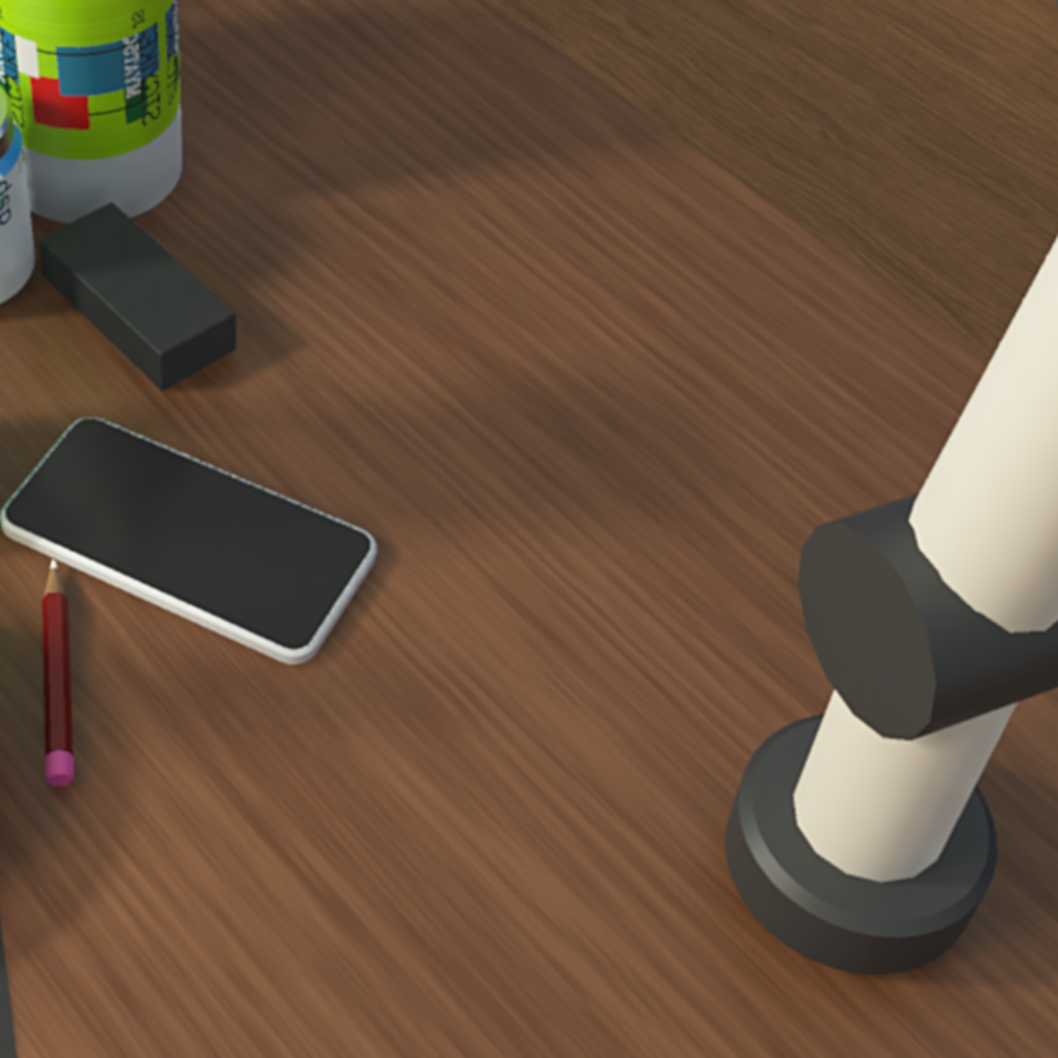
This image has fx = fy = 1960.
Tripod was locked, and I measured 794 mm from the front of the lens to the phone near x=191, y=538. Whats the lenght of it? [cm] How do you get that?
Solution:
Depth = 79.4 cm (your figure)
Opposite edges: (37, 465), (345, 606)
Size in pixels = √((345 - 37)² + (606 - 465)²) = 339 px
True size = depth × size in pixels / focal length = 79.4 × 339 / 1960 = 13.7 cm
